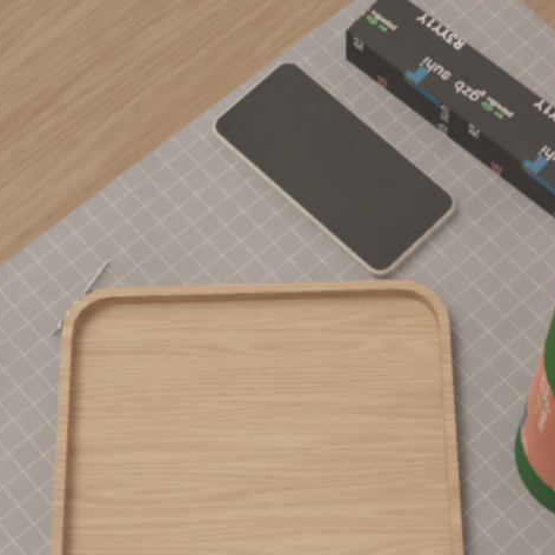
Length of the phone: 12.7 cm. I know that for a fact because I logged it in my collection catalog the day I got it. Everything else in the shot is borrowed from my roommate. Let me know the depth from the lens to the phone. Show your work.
True size ~ 12.7 cm, as given
Opposite edges: (248, 91), (422, 244)
Size in pixels = sqrt((422 - 248)**2 + (244 - 91)**2) = 232 px
Focal length ~ 1570 px
Distance from the camera = focal length * true size / size in pixels = 1570 * 12.7 / 232 = 85.9 cm
